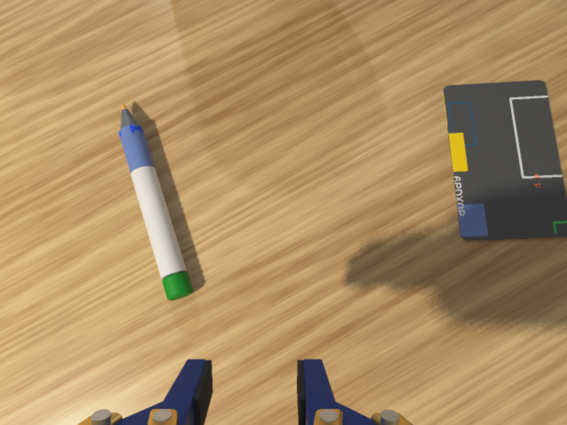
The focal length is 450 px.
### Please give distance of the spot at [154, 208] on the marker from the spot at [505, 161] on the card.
Roughly 18 centimetres.

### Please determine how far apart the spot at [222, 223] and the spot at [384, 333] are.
Roughly 10 centimetres.

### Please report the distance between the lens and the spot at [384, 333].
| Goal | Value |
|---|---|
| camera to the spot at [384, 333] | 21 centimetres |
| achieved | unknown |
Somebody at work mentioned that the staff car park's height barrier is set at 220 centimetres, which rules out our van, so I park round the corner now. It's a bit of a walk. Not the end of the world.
Roughly 22 centimetres.

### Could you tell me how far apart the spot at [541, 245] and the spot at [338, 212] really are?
Roughly 10 centimetres.

